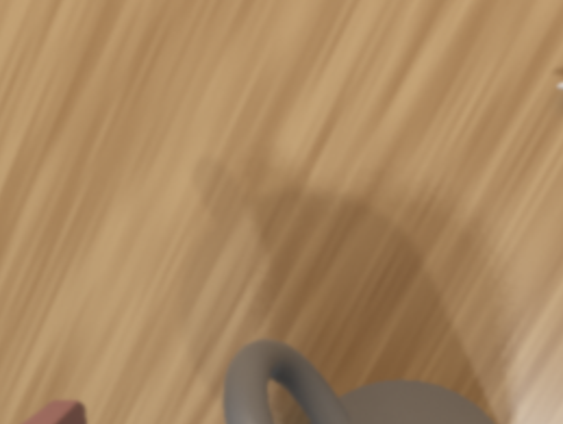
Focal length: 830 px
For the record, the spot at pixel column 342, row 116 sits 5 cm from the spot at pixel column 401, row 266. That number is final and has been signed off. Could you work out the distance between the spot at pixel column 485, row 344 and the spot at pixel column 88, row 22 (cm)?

15.7

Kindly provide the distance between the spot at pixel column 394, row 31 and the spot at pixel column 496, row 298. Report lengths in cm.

8.8

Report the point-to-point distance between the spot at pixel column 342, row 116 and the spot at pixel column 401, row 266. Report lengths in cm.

5

